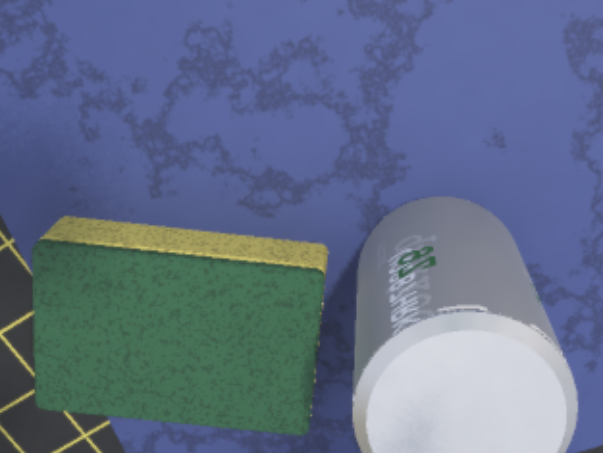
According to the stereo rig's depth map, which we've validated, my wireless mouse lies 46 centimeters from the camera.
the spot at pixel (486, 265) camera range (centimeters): 29.7
